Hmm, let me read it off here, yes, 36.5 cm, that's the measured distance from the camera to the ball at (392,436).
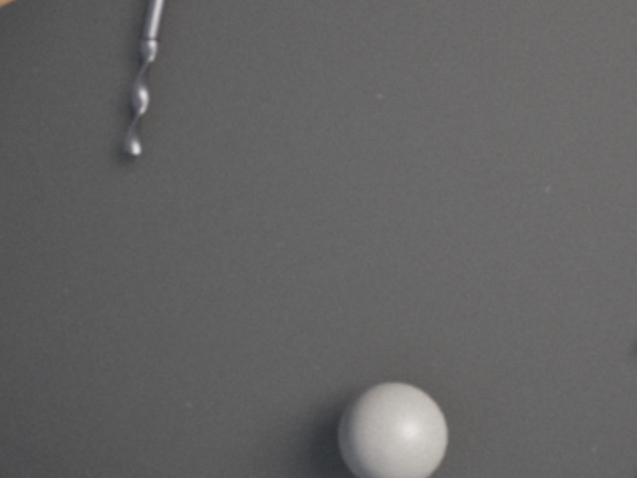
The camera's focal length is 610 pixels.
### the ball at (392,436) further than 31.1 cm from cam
yep

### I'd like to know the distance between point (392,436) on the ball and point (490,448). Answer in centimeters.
~10.4 cm

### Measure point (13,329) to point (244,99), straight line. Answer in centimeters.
~29.7 cm

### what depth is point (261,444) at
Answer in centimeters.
~46 cm

